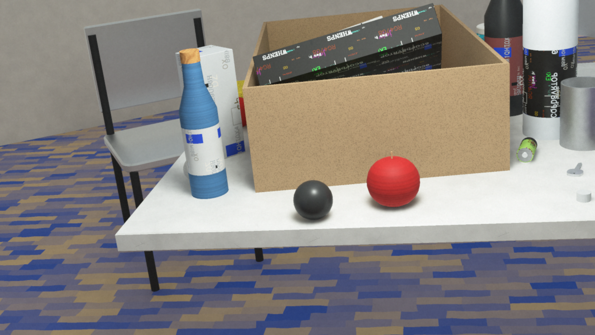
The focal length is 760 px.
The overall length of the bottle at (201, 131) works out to 24cm.
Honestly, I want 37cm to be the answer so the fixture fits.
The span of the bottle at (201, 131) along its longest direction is 24cm.
